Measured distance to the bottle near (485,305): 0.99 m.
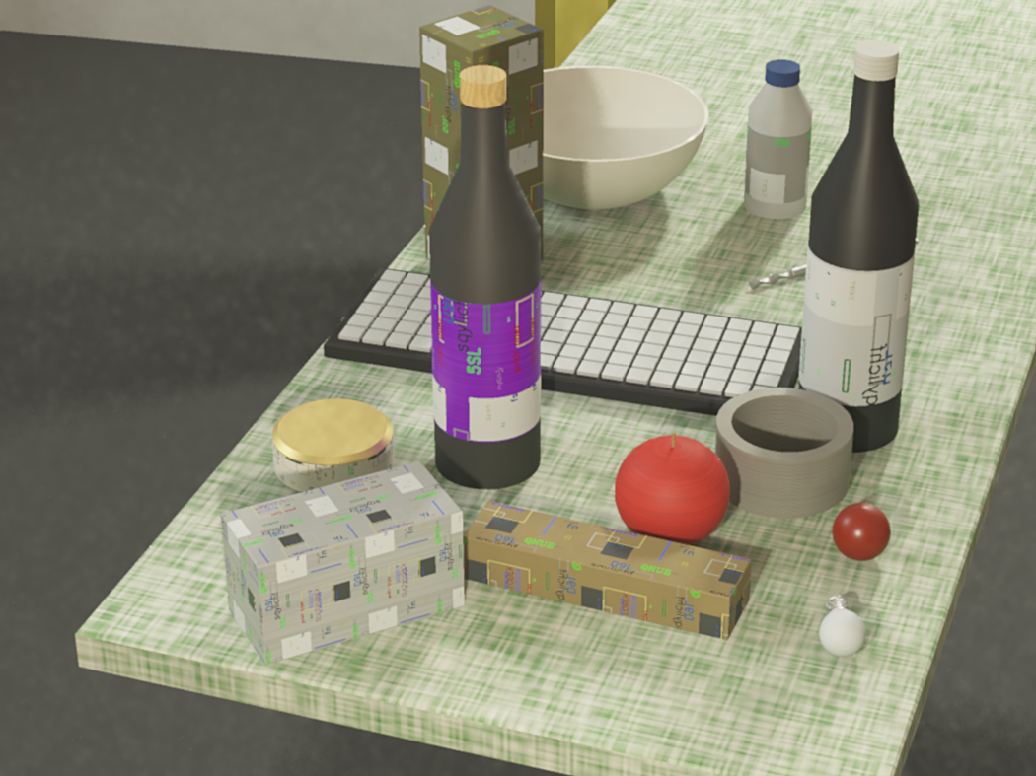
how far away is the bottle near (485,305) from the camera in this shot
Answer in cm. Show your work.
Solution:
Distance ≈ 99.0 cm (your figure)
No estimate is needed, so the answer is 99.0 cm.
